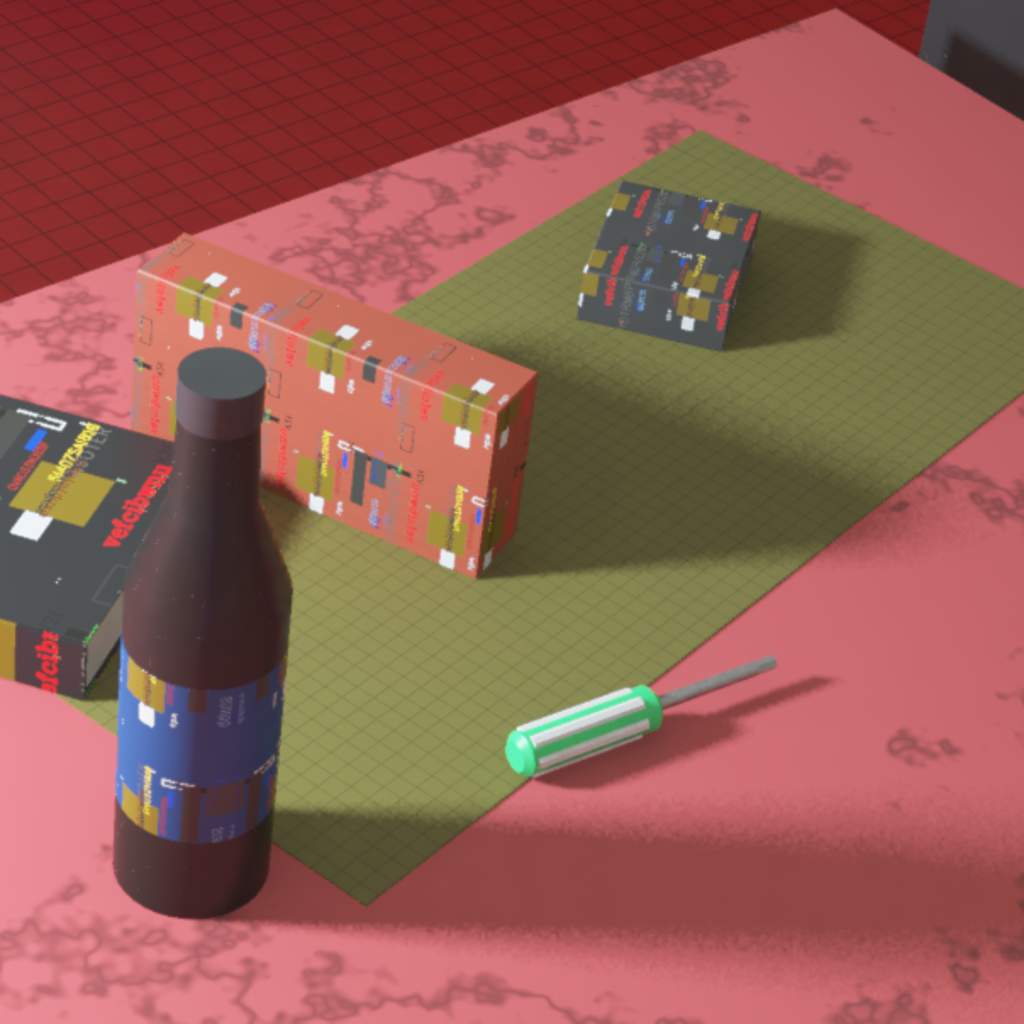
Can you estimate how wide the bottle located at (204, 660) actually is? Roughly 5.8 cm.
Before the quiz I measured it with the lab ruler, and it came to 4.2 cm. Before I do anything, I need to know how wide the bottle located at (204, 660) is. 4.2 cm.
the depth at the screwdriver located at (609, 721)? Roughly 87.1 cm.
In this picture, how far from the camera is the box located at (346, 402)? Roughly 92.4 cm.
